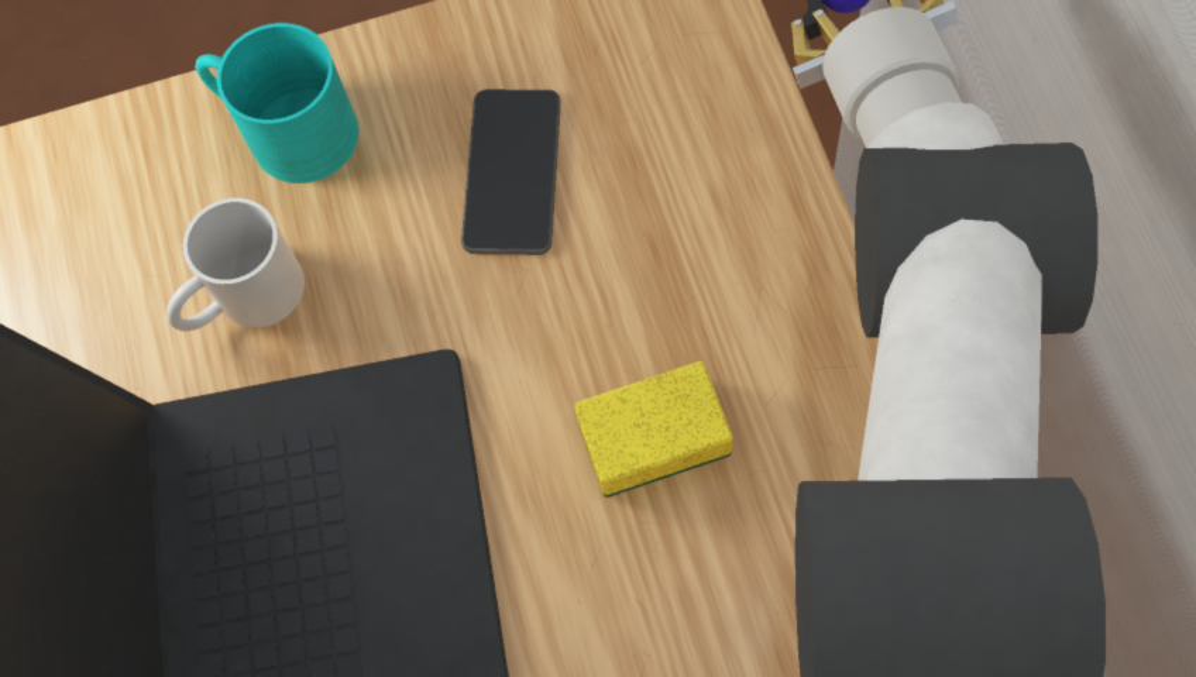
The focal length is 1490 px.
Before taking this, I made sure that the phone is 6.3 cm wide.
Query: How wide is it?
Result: 6.3 cm.
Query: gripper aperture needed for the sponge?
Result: 9 cm.
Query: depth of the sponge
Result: 95.6 cm.
